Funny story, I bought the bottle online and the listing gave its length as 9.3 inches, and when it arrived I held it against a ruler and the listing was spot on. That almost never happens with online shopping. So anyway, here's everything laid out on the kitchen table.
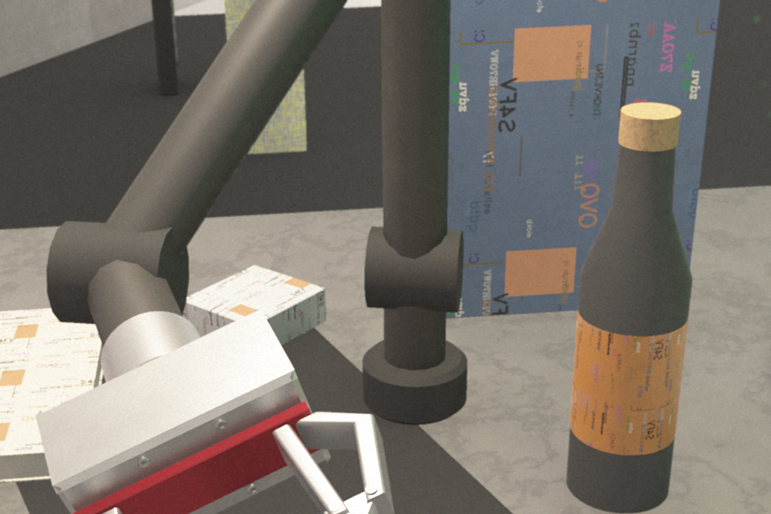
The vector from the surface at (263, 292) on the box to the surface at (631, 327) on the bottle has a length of 13.5 inches.
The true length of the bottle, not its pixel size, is 9.3 inches.
